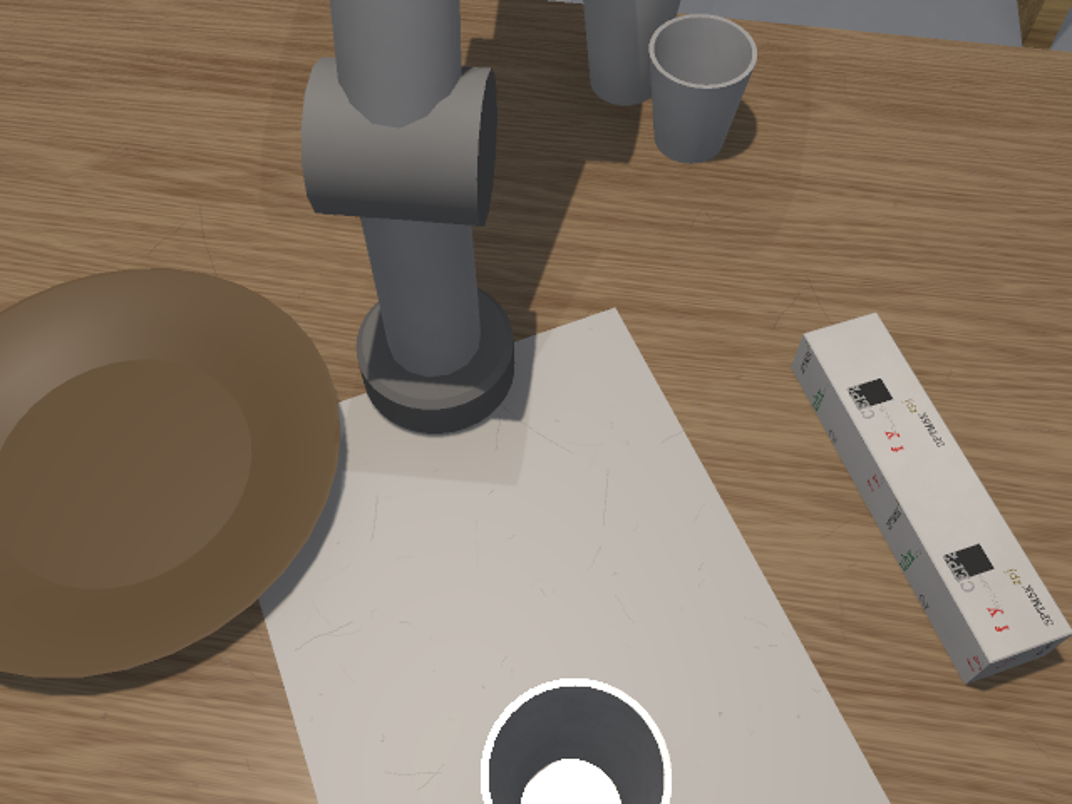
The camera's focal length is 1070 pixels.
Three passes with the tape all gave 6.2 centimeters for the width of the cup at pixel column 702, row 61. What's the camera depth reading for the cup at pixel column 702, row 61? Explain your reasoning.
Real size ≈ 6.2 cm (your figure)
Edges: (651, 70), (738, 105)
Size in pixels = sqrt((738 - 651)^2 + (105 - 70)^2) = 94 px
Depth = focal length * real size / size in pixels = 1070 * 6.2 / 94 = 70.6 cm
